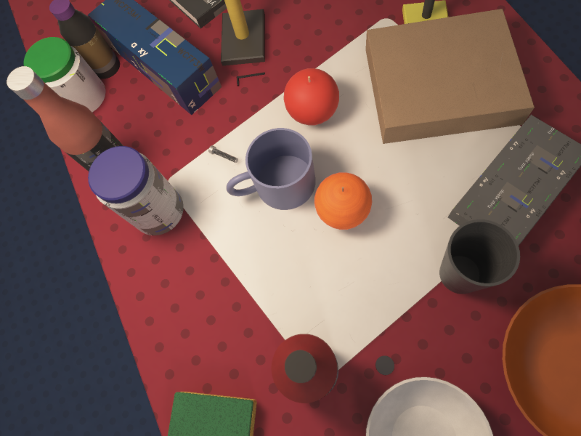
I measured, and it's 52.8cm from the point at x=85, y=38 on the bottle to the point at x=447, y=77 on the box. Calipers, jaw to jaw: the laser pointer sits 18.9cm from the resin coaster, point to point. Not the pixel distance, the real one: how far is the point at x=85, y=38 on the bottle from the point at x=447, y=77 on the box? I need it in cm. 52.8
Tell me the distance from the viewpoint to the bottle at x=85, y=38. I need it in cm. 68.2
